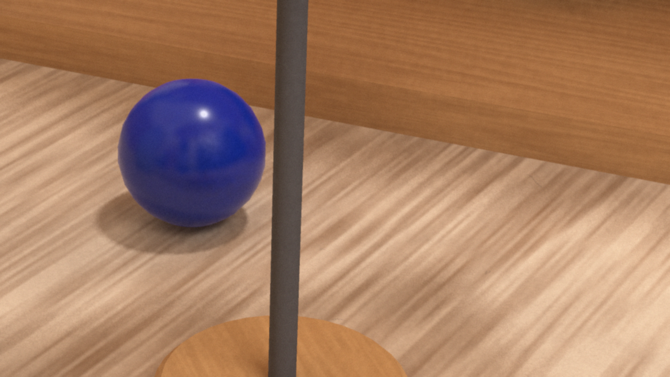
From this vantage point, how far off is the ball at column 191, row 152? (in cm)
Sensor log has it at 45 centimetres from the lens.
45
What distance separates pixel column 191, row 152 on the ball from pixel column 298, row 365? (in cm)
7.5
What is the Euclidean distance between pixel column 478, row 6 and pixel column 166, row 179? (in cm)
17.4
